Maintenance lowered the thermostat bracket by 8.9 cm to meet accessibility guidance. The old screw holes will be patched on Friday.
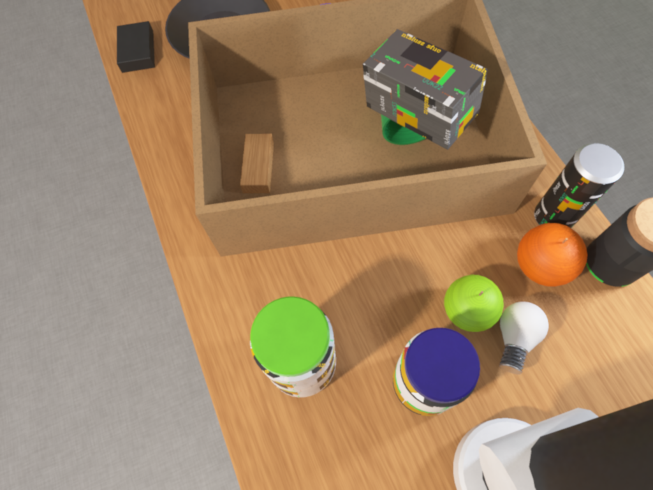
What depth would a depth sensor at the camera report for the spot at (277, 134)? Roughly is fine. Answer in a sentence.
The spot at (277, 134) sits about 72 cm away.
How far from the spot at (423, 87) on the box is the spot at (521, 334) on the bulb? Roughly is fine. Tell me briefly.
Somewhere around 30 cm.
